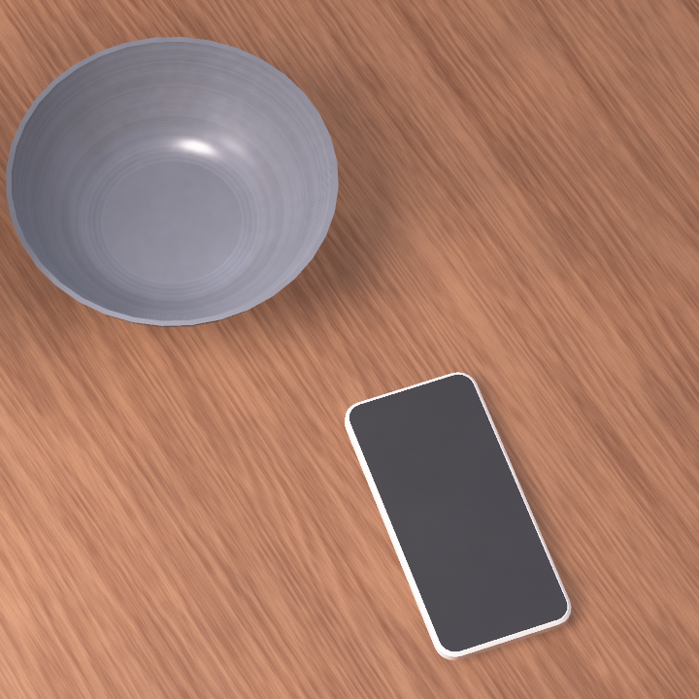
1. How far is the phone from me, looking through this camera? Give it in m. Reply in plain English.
Seen from the camera, the phone lies at a depth of 1.88 m.
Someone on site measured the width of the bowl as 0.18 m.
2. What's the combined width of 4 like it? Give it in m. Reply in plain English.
It works out to 0.72 m.
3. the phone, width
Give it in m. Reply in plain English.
For the phone, the width is 0.08 m.
